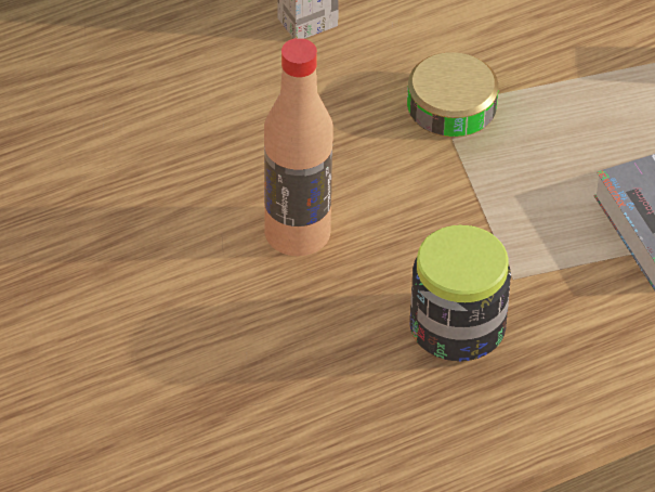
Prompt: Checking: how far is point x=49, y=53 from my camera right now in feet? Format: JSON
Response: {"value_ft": 8.8}

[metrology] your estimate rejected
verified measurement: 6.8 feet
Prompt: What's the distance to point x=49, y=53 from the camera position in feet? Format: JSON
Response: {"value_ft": 6.8}

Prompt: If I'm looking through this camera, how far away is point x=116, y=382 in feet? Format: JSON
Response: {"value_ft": 6.1}

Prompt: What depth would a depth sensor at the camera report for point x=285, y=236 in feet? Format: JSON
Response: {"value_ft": 6.3}

